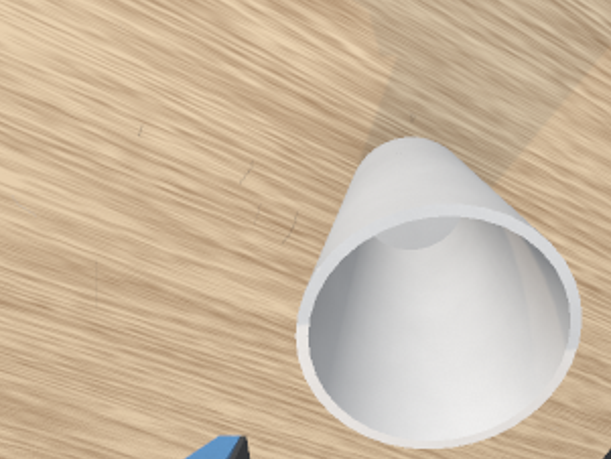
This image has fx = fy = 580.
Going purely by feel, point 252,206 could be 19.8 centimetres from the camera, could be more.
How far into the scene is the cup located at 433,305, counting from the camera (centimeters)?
21.1 centimeters

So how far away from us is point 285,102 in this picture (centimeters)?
23.6 centimeters

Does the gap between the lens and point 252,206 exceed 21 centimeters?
yes

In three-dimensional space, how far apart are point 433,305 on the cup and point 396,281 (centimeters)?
2.1 centimeters

